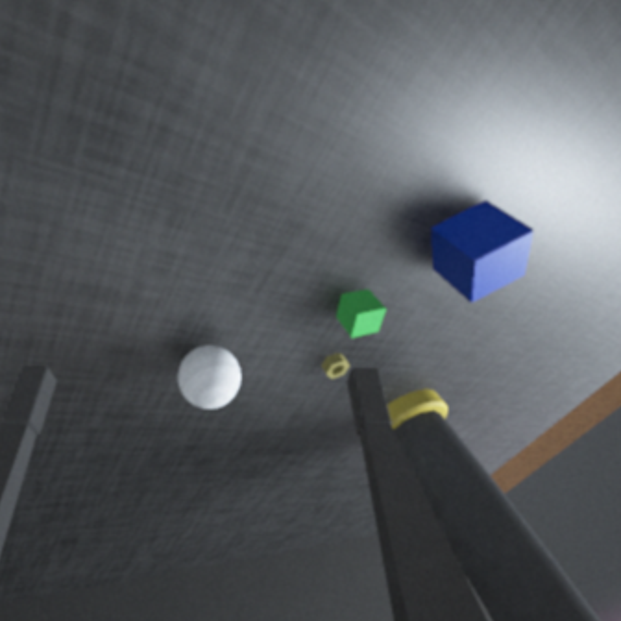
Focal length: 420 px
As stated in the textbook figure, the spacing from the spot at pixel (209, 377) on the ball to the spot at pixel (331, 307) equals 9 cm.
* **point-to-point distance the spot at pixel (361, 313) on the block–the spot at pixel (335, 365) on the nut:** 6 cm
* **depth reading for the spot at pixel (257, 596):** 48 cm
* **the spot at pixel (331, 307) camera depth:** 27 cm
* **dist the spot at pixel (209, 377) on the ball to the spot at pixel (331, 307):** 9 cm
